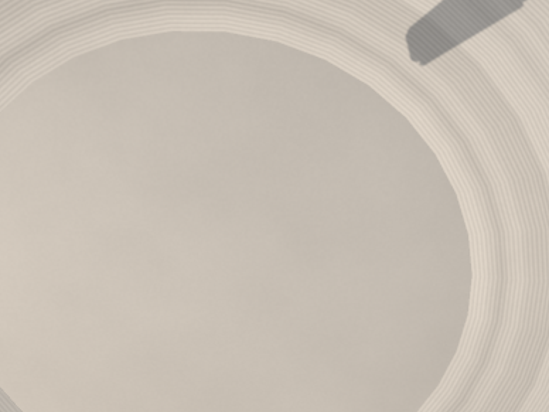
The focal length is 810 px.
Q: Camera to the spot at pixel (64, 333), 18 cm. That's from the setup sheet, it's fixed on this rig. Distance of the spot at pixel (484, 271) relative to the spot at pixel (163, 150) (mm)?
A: 71 millimetres
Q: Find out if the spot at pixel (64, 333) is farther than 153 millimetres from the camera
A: yep
